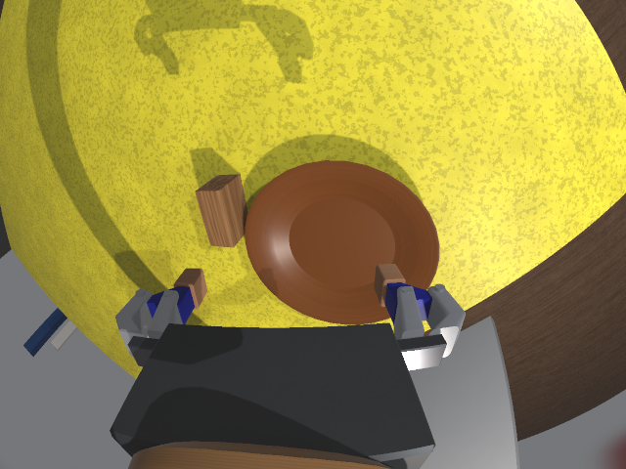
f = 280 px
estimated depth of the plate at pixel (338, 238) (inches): 11
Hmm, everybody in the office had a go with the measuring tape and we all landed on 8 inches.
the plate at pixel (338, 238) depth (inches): 8
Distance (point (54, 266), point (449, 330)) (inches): 26
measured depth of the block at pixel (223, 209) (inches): 7
